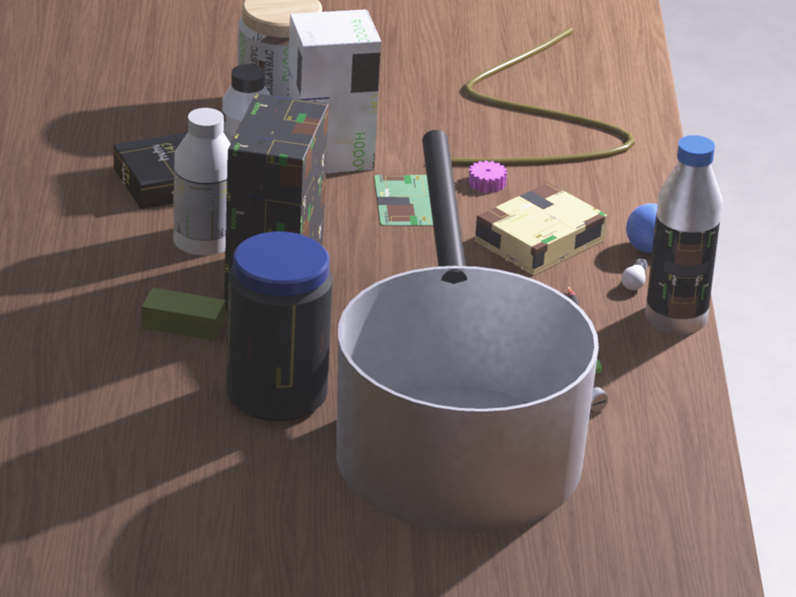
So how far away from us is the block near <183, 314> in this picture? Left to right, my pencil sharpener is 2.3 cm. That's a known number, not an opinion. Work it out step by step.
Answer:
True size ≈ 3.6 cm
Endpoints: (179, 334), (186, 293)
Size in the image = √((186 − 179)² + (334 − 293)²) = 42 px
Focal length ≈ 3060 px
Distance = focal length × true size / size in the image = 3060 × 3.6 / 42 = 262.3 cm
